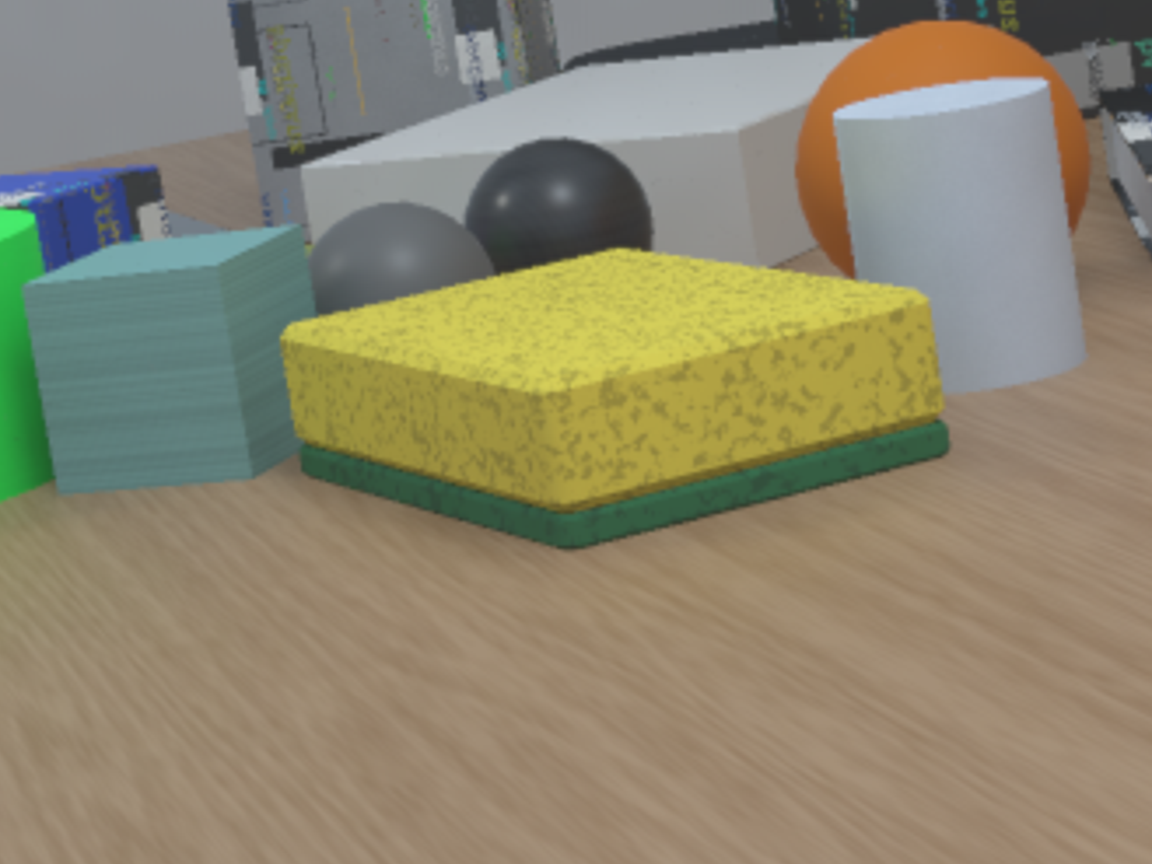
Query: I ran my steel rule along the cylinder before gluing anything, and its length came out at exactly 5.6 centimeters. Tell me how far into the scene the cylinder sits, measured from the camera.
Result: 77.8 centimeters
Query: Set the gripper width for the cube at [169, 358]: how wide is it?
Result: 4.6 centimeters
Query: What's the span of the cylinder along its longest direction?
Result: 5.6 centimeters
